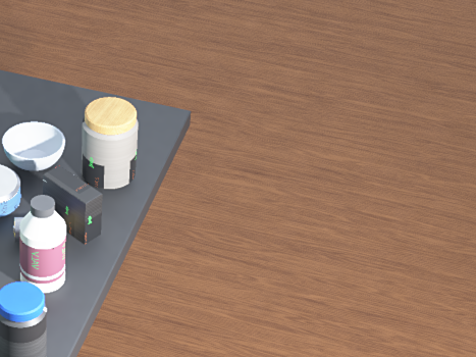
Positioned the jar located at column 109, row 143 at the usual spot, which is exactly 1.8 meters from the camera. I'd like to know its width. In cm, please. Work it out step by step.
Distance = 180.0 cm (from the question)
Edges: (82, 143), (137, 143)
Span in the image = 137 - 82 = 55 px
Focal length ≈ 1420 px
True span = distance × span in the image / focal length = 180.0 × 55 / 1420 = 7.0 cm
